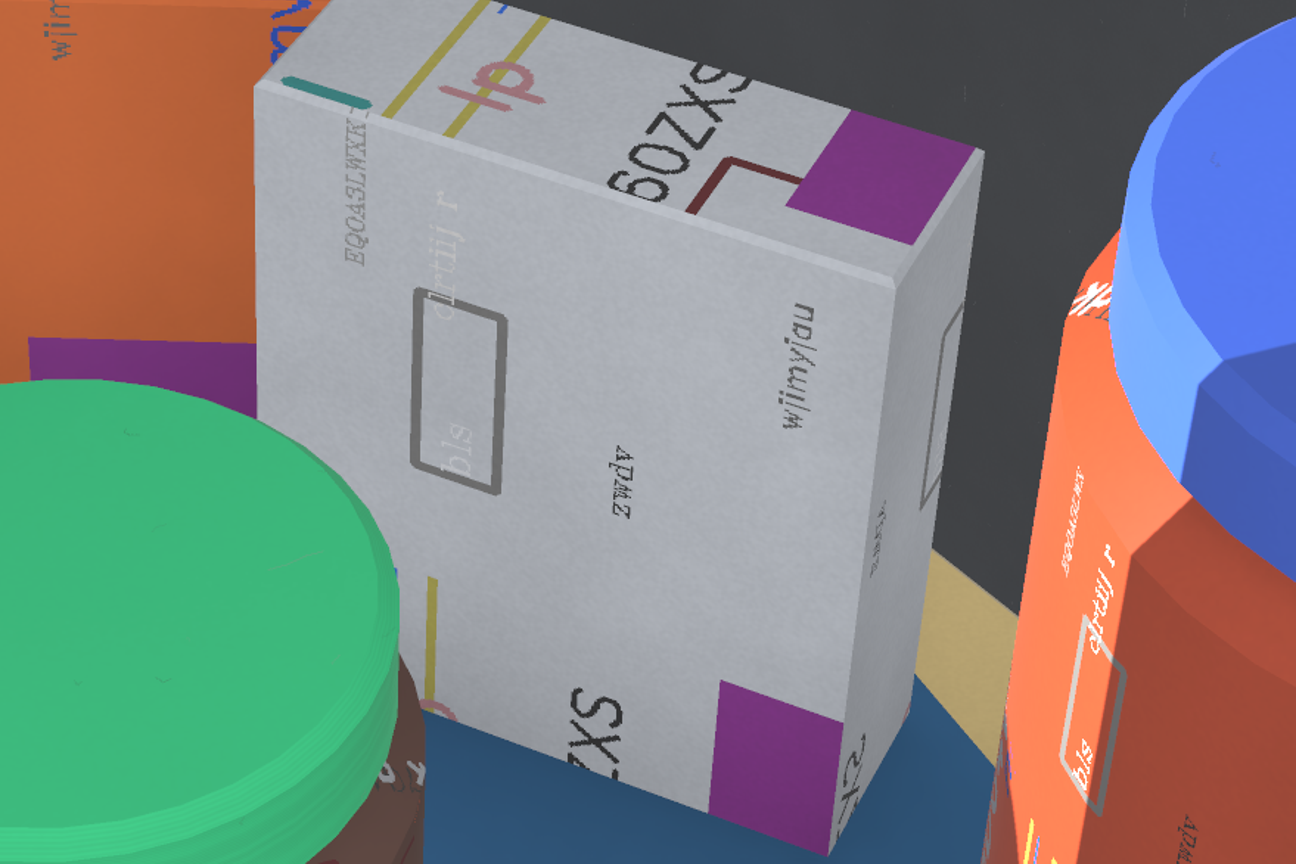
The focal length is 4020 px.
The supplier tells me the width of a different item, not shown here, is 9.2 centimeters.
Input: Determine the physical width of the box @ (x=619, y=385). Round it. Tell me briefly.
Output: Probably around 8 centimeters.
